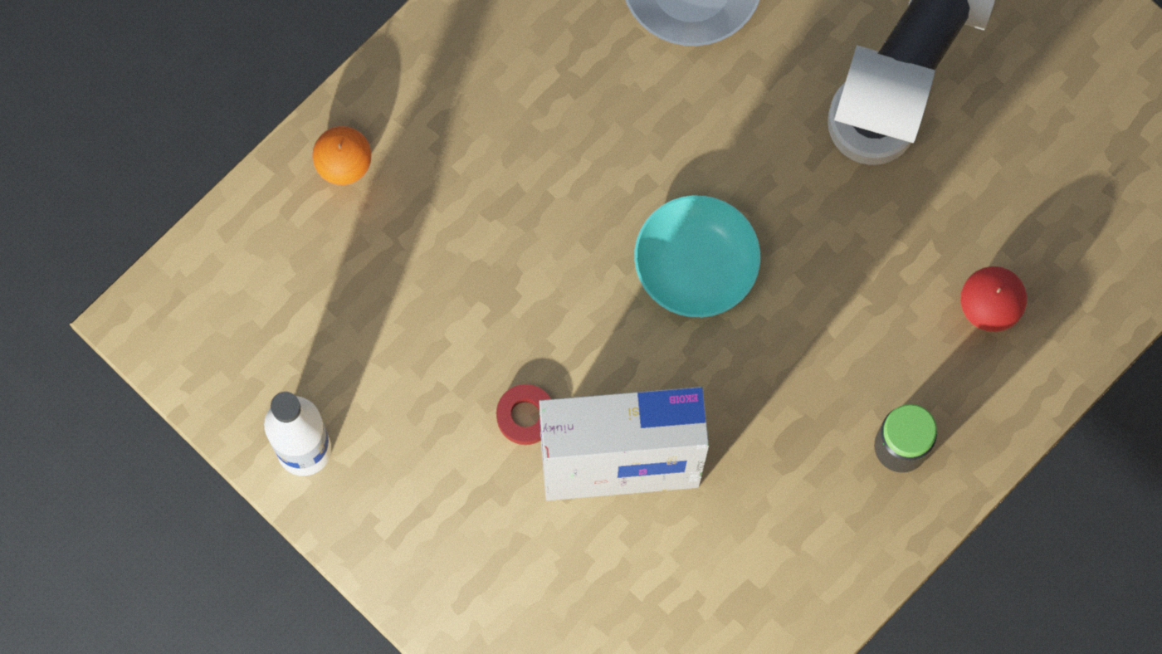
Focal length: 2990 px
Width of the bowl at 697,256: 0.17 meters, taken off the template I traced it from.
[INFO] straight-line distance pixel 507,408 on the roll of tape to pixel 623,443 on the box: 0.33 meters.
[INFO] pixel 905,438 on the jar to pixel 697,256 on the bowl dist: 0.4 meters.
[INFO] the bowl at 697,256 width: 0.17 meters.
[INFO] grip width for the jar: 0.07 meters.
